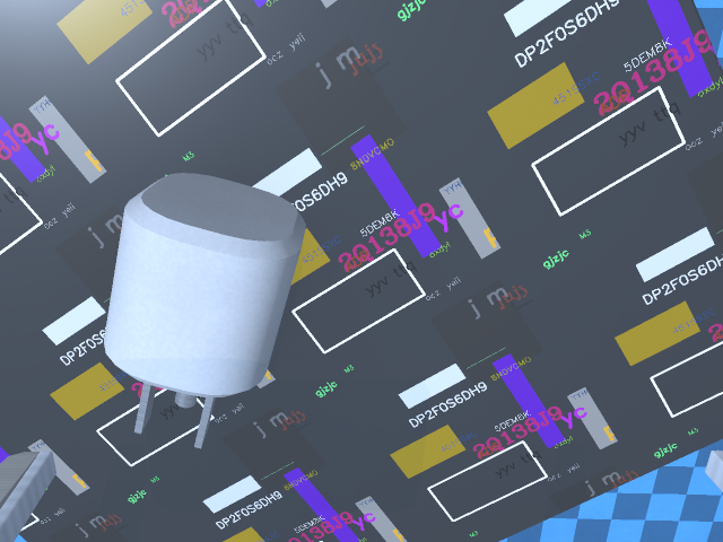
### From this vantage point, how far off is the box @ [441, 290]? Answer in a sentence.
Seen from the camera, the box @ [441, 290] lies at a depth of 0.139 metres.

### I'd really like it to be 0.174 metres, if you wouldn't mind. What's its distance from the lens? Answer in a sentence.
Measured from the camera, the box @ [441, 290] is 0.139 metres away.

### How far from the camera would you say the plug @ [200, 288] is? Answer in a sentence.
The distance from the camera to the plug @ [200, 288] is 0.096 metres.

